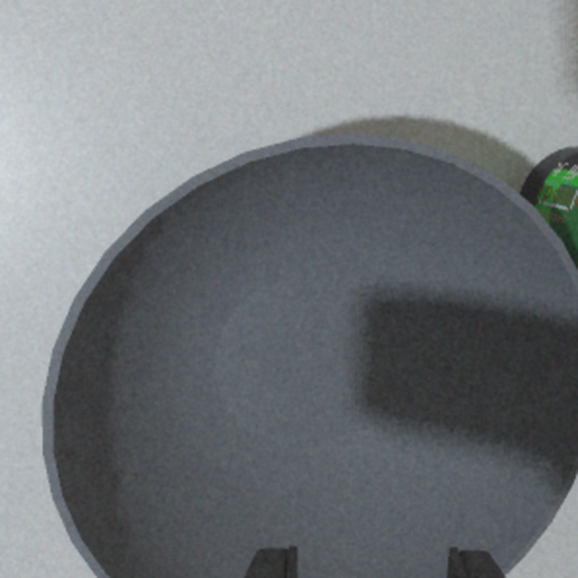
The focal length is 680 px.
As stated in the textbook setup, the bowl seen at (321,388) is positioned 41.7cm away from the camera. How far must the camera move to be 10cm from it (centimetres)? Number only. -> 31.7
